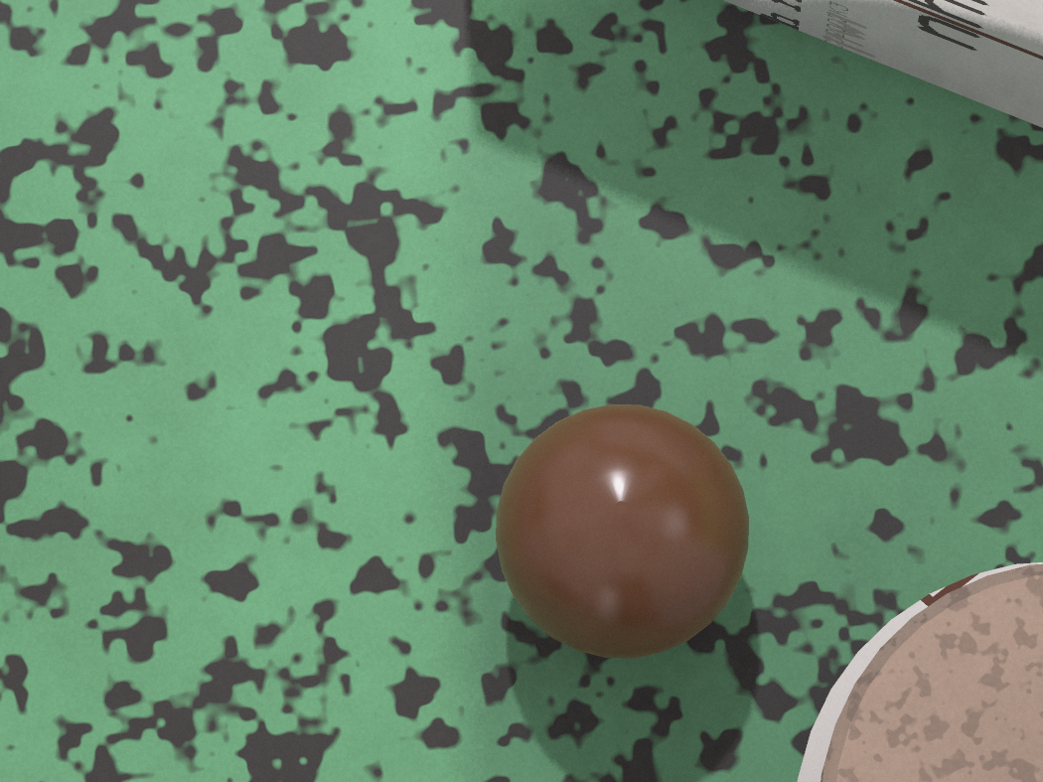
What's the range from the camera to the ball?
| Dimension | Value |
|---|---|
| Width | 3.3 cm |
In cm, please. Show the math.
Real size ≈ 3.3 cm, as given
Edges: (496, 531), (748, 531)
Size in the image = 748 - 496 = 252 px
Focal length ≈ 4100 px
Distance = focal length · real size / size in the image = 4100 · 3.3 / 252 = 53.7 cm
